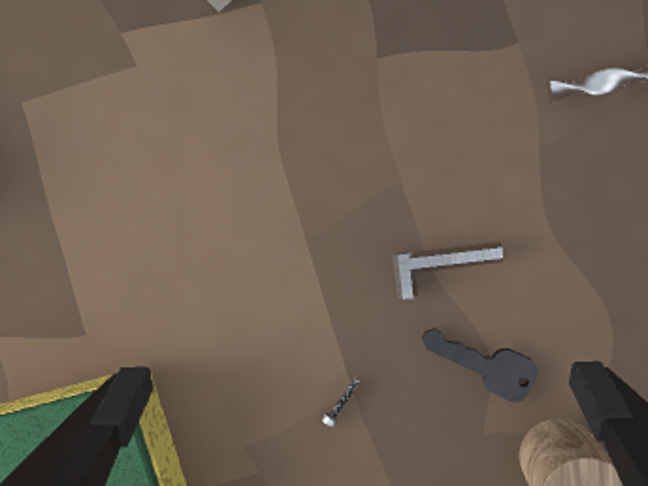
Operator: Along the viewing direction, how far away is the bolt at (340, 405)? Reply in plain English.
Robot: Approximately 255 mm.
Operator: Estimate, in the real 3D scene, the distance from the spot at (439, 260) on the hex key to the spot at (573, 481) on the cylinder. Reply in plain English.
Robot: Somewhere around 89 mm.
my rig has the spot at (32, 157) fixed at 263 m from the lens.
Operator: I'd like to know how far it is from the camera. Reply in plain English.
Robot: Roughly 263 mm. The 263 m figure must have the wrong number or unit.
